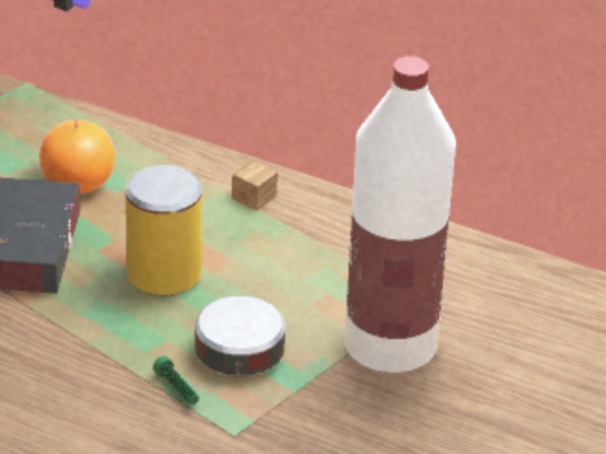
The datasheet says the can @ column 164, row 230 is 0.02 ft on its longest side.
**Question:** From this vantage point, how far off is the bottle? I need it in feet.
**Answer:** ~6.5 ft.

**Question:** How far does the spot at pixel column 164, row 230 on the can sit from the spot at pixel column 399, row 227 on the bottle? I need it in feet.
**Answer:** ~0.8 ft.

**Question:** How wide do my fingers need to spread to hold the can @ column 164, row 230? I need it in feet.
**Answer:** ~0.2 ft.

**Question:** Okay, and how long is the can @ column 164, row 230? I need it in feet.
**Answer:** About 0.4 ft, going by the photo. Is 0.02 ft a typo?

